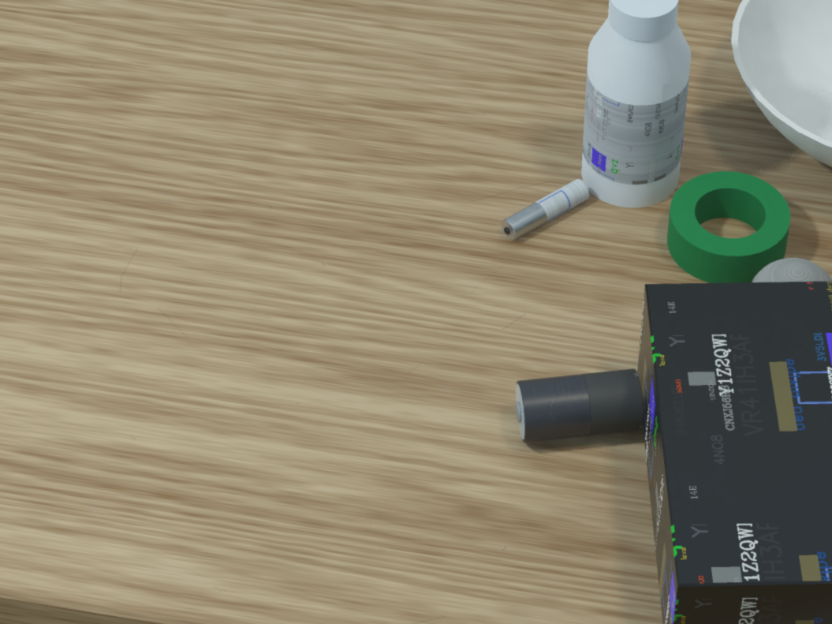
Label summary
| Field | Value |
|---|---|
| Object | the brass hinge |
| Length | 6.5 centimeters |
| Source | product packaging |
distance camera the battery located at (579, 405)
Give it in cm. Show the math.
True size: about 5.2 cm
Opposite edges: (515, 412), (642, 399)
Size in the image = sqrt((642 - 515)^2 + (412 - 399)^2) = 128 px
Focal length: about 2250 px
Distance = focal length * true size / size in the image = 2250 * 5.2 / 128 = 91.4 cm
